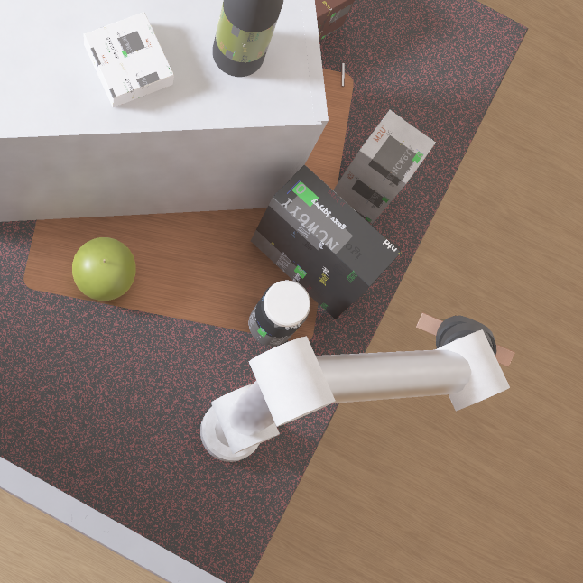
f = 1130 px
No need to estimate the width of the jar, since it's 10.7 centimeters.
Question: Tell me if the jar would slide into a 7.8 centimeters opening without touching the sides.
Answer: No.

